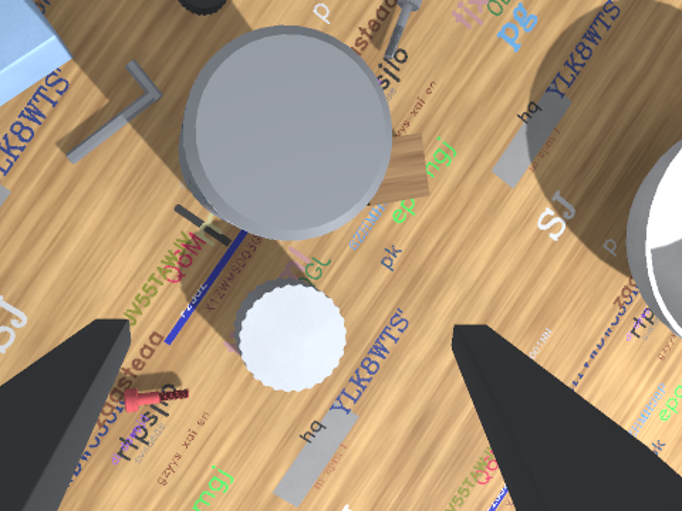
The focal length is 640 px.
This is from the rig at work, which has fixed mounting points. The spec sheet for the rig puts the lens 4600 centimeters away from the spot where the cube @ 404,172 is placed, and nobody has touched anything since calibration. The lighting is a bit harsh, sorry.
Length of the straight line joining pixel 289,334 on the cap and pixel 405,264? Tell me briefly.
Estimated: 8 centimeters.
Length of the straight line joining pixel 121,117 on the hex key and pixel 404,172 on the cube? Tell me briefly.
Straight line: 14 centimeters.
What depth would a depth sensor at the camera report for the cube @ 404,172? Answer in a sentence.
It looks closer to 31 centimeters, so I'd double-check that 4600 centimeters.
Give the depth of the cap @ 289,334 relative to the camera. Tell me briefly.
Around 31 centimeters.
